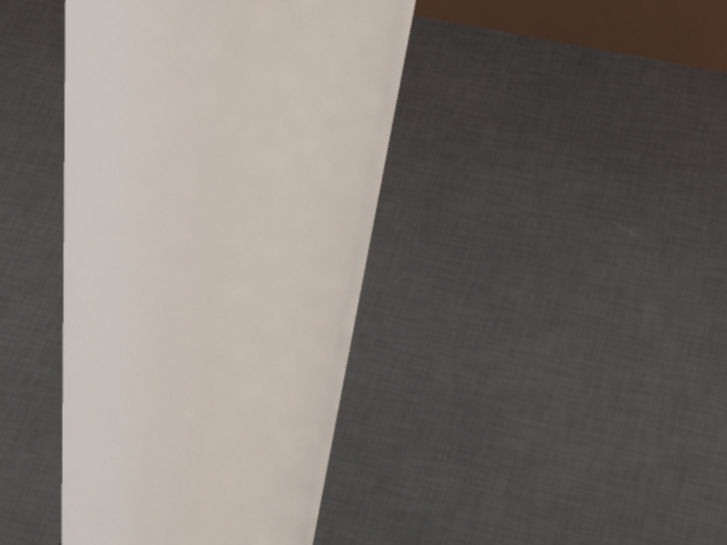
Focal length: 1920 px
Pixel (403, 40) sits 45 centimeters from the camera.
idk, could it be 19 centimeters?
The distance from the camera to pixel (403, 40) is 45 centimeters.
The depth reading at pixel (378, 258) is 100 centimeters.
